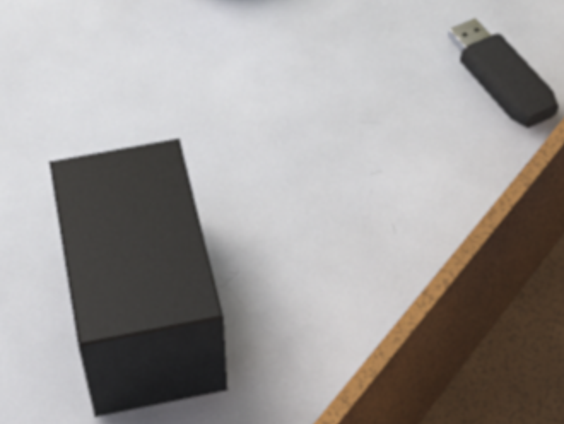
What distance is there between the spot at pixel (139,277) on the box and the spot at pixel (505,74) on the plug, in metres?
0.165 m.

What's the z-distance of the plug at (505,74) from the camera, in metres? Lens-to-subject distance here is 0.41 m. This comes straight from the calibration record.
0.41 m.

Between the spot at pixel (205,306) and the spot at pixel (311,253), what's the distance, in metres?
0.065 m.

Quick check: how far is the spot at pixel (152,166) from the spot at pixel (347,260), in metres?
0.068 m.

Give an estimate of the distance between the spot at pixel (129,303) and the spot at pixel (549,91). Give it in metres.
0.162 m.

